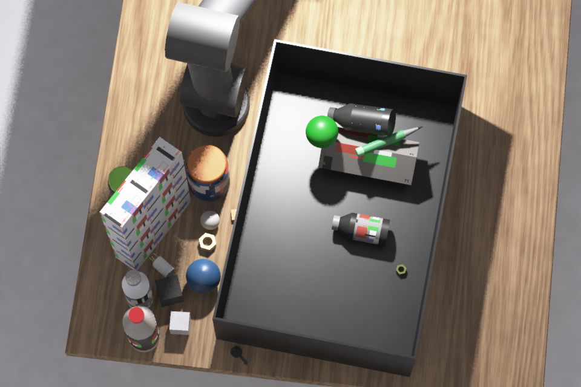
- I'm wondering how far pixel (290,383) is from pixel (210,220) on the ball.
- Around 0.84 metres.
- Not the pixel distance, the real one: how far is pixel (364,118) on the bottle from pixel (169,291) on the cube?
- Around 0.53 metres.
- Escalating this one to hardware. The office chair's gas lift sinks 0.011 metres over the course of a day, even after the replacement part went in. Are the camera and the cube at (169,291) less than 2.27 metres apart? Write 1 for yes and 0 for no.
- 0
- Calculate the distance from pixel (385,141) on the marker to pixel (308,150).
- Around 0.19 metres.
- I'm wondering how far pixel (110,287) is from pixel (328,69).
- Around 0.64 metres.
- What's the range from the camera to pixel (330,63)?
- Around 3.47 metres.
